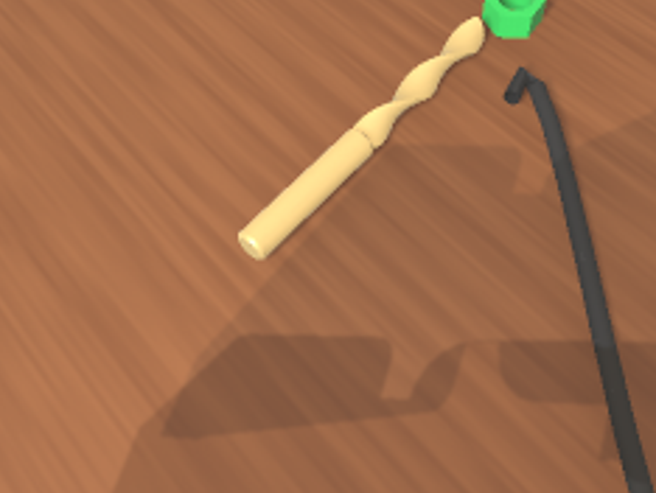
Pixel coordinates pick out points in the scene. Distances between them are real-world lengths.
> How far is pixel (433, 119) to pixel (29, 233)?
My estimate is 94 mm.
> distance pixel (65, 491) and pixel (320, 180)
approx 79 mm
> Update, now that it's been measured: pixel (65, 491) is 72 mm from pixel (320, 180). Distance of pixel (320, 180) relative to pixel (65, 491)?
That's given as 72 mm.
